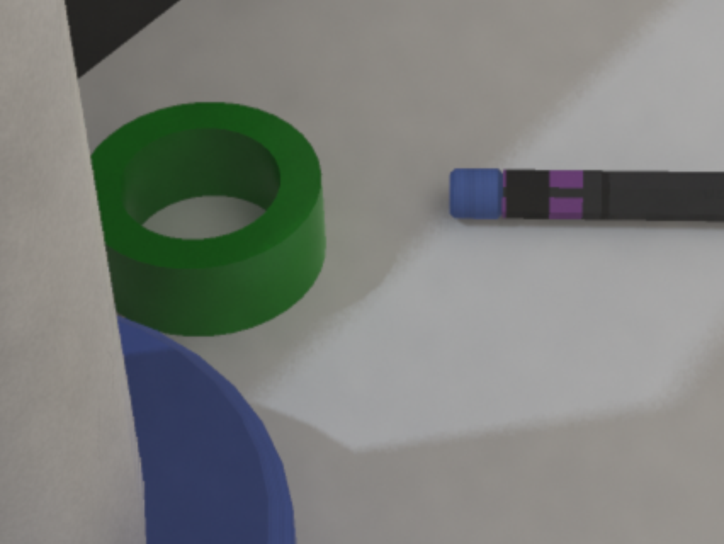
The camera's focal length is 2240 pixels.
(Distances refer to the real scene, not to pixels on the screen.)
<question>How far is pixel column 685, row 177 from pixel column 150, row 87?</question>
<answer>Close to 12.1 cm.</answer>
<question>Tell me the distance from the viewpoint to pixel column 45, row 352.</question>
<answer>Somewhere near 30.5 cm.</answer>
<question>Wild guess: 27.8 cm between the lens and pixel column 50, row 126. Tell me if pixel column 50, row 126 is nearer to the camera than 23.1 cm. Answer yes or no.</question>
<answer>no</answer>
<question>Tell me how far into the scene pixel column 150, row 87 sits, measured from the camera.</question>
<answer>49.4 cm.</answer>
